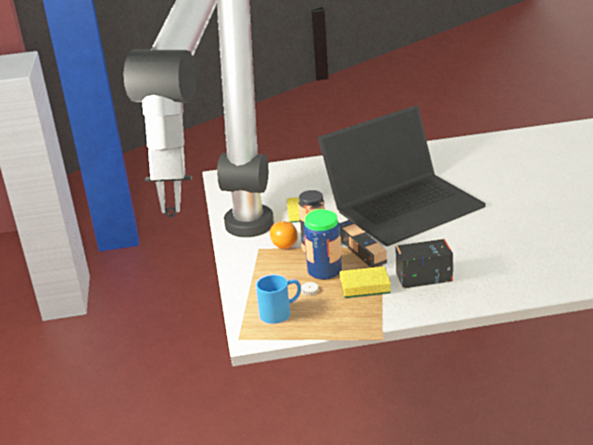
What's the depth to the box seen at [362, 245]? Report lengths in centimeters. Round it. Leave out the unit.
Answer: 206
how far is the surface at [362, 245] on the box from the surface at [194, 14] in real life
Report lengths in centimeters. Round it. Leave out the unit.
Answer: 69
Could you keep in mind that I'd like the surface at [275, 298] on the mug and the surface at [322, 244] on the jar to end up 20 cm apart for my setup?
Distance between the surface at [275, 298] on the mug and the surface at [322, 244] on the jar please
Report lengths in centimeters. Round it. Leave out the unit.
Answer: 19
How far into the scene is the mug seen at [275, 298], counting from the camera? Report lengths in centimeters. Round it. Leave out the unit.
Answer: 184
